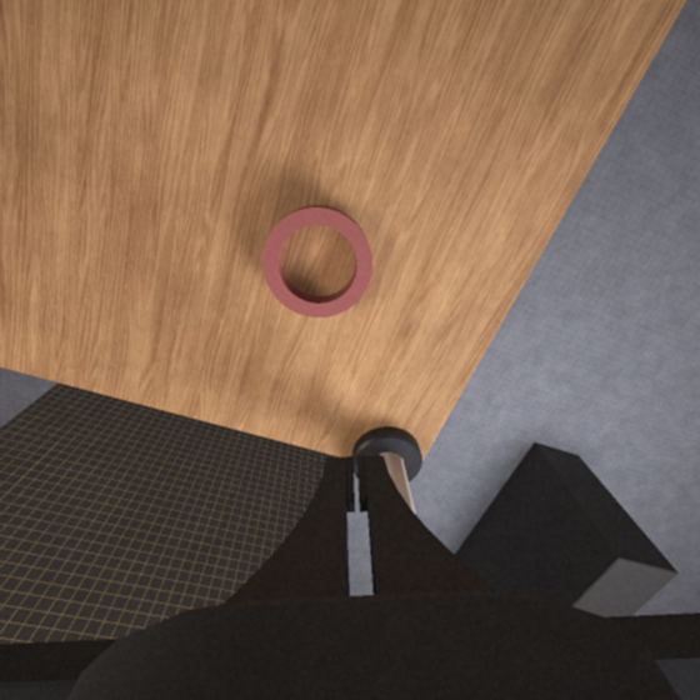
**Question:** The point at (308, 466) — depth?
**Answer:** 87 cm

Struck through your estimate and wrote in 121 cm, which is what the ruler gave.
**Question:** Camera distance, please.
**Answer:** 121 cm

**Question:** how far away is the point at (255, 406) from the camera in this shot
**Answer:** 65 cm

